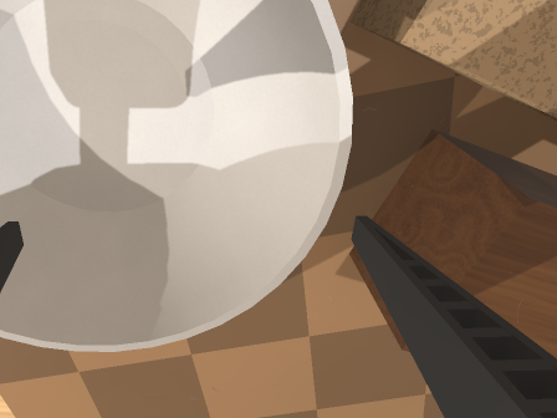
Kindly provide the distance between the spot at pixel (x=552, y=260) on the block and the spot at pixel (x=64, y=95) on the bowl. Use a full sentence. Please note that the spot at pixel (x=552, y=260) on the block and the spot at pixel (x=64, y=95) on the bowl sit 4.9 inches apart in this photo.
The distance from the spot at pixel (x=552, y=260) on the block to the spot at pixel (x=64, y=95) on the bowl is 4.9 inches.
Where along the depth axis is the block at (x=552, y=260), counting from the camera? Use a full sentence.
The scene depth at the block at (x=552, y=260) is 4.4 inches.
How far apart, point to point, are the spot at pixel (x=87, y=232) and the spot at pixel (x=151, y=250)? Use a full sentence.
The segment joining the spot at pixel (x=87, y=232) and the spot at pixel (x=151, y=250) has a length of 0.8 inches.
